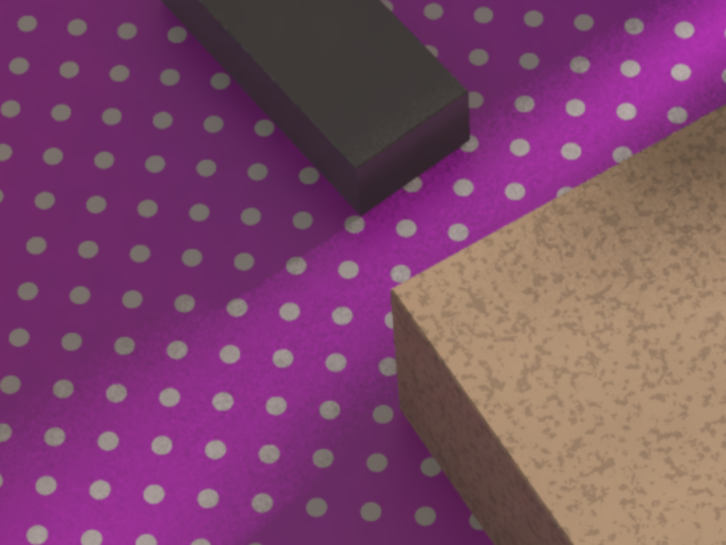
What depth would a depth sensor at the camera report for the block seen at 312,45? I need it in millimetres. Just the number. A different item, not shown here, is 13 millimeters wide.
1149

